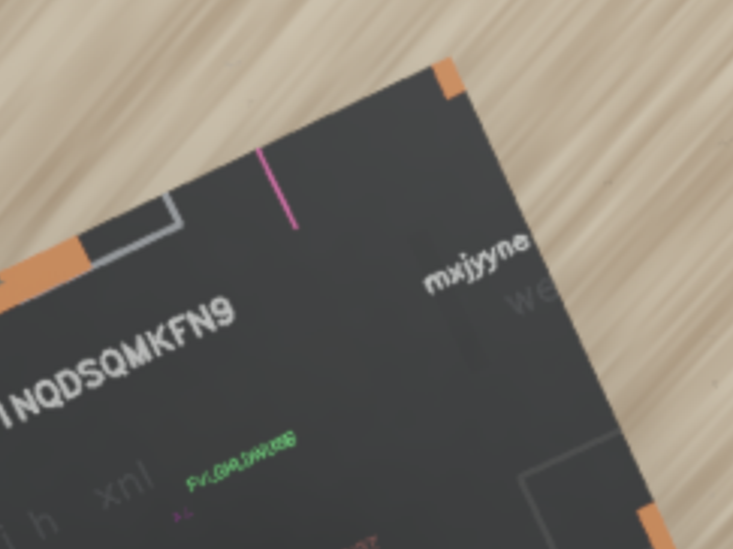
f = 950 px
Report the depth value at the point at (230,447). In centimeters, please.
21.3
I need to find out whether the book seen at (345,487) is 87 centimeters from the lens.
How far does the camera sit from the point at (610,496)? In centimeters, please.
20.9
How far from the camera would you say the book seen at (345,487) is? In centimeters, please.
21.2
